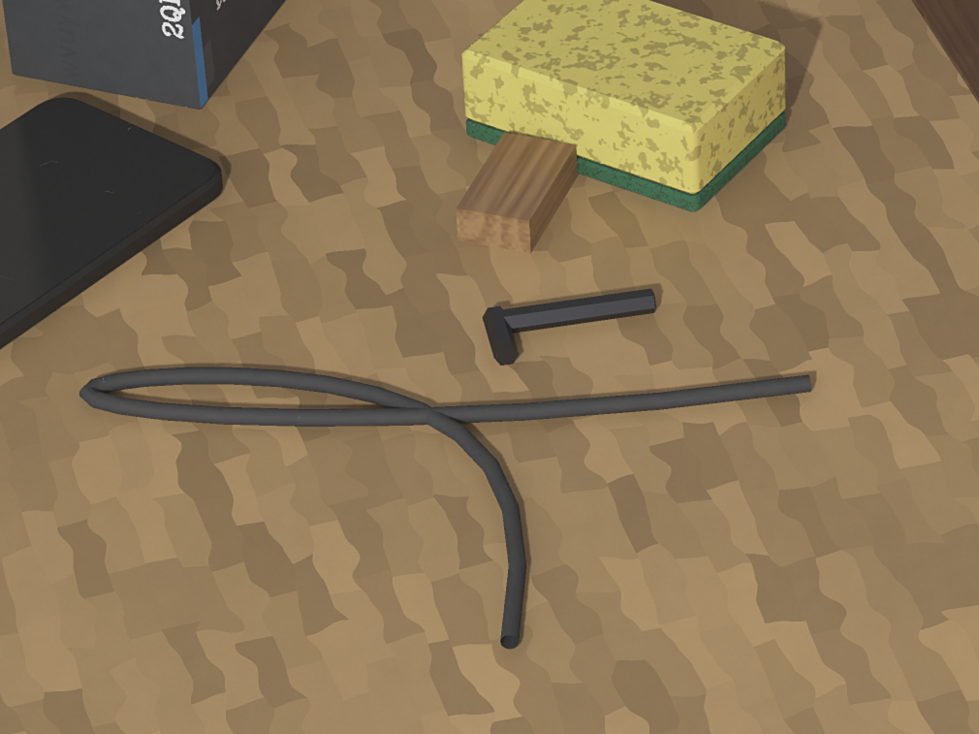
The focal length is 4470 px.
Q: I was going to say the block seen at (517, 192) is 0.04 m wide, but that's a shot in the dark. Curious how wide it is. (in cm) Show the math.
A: Distance ≈ 136.8 cm
Endpoints: (480, 170), (553, 214)
Span in the image = sqrt((553 - 480)^2 + (214 - 170)^2) = 85 px
Physical span = distance * span in the image / focal length = 136.8 * 85 / 4470 = 2.6 cm
